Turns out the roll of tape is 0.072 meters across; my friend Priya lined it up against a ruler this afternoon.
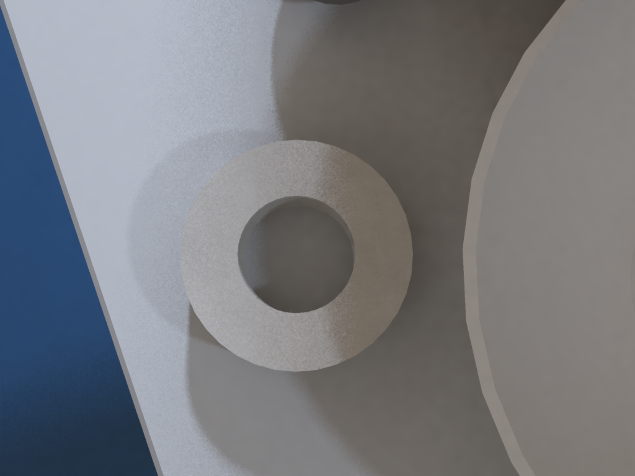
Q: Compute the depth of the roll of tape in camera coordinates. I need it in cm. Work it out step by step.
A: Physical size = 7.2 cm (given)
Endpoints: (214, 337), (378, 173)
Apparent size = sqrt((378 - 214)^2 + (337 - 173)^2) = 232 px
Focal length ≈ 870 px
Distance = focal length * physical size / apparent size = 870 * 7.2 / 232 = 27.0 cm
